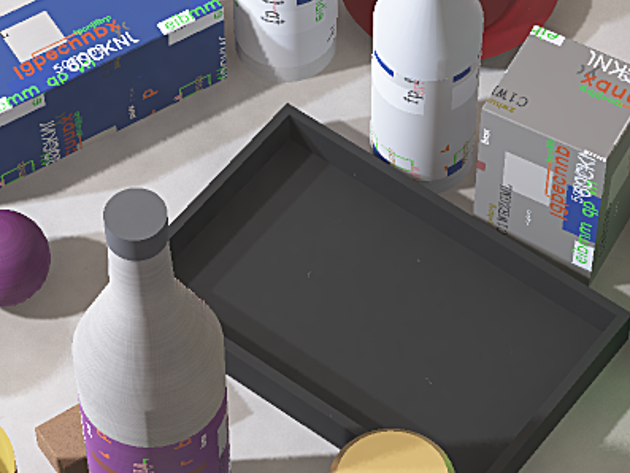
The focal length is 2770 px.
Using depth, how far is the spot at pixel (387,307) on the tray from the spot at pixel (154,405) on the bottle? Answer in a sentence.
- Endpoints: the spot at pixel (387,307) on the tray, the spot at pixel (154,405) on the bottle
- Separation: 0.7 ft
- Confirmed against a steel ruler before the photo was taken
The direct distance between the spot at pixel (387,307) on the tray and the spot at pixel (154,405) on the bottle works out to 0.7 ft.
